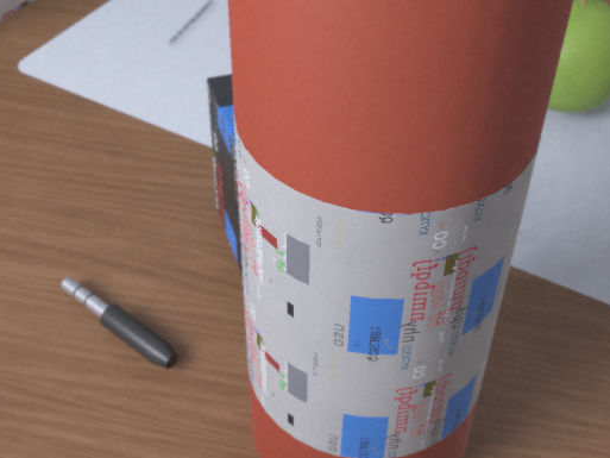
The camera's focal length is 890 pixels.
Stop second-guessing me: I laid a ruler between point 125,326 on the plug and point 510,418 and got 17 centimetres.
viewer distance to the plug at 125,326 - 39.4 centimetres
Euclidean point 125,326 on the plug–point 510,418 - 17 centimetres
